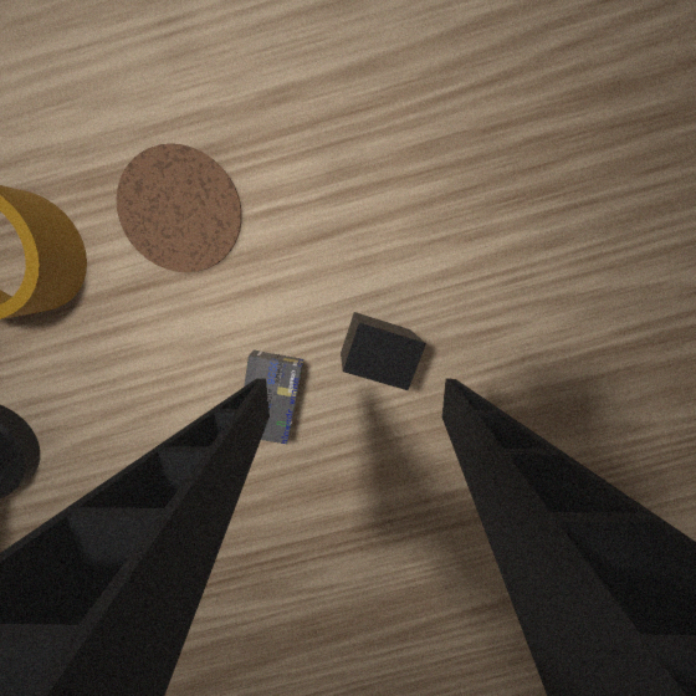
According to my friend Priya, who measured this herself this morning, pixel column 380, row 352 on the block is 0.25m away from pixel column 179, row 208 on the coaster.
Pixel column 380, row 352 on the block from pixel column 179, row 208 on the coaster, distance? 0.25m.
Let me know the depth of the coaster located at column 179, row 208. 0.357m.
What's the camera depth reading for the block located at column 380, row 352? 0.338m.
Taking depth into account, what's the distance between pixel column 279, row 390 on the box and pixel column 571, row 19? 0.467m.
